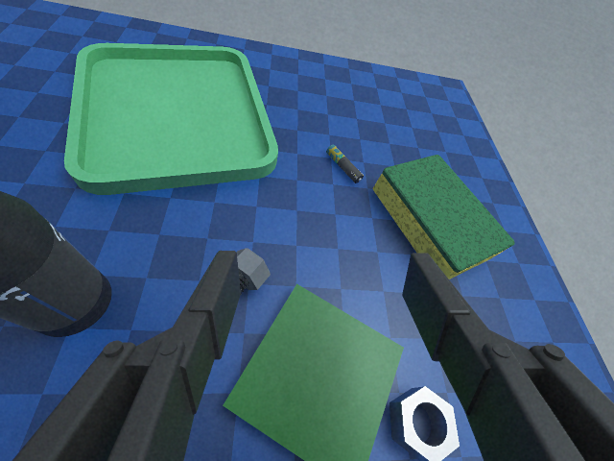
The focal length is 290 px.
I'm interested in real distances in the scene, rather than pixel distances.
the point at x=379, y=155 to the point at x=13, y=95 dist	0.336 m
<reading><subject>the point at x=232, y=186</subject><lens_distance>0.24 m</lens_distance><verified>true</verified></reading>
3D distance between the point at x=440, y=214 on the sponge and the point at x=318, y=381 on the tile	0.153 m
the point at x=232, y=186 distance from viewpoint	0.24 m
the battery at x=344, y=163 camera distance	0.266 m
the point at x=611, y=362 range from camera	0.903 m
